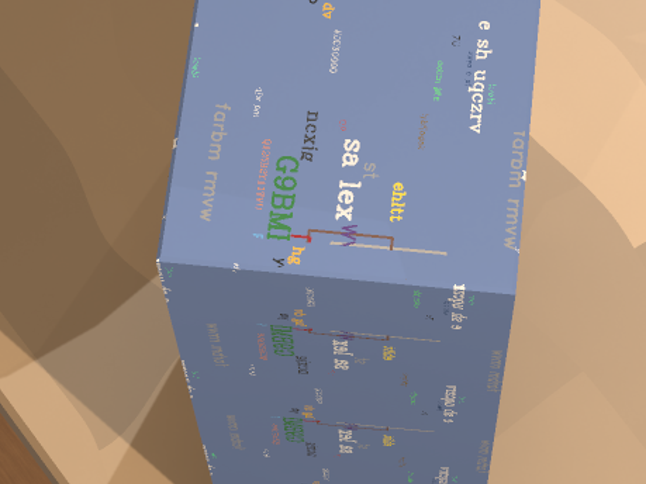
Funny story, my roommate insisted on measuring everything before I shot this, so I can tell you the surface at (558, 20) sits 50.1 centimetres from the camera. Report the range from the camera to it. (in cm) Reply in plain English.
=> Depth: 50.1 centimetres.
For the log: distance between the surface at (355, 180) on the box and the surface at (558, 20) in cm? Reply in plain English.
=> Straight line: 18.6 centimetres.
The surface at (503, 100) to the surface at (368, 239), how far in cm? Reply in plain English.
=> Straight line: 3.1 centimetres.
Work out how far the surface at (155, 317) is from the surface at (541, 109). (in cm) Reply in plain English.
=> 9.9 centimetres
